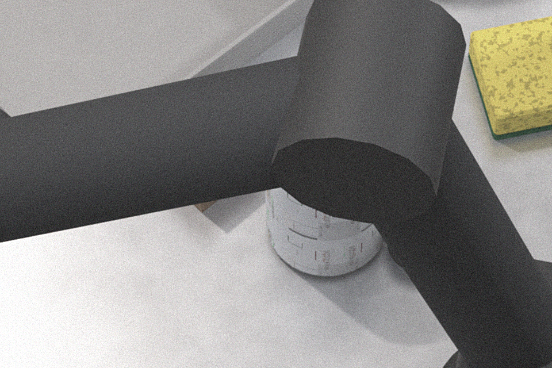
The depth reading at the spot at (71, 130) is 116.6 cm.
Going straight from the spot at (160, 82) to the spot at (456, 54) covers 43.3 cm.
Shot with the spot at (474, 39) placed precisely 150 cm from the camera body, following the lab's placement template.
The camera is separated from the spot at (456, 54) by 112.1 cm.
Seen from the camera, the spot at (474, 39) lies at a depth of 150 cm.
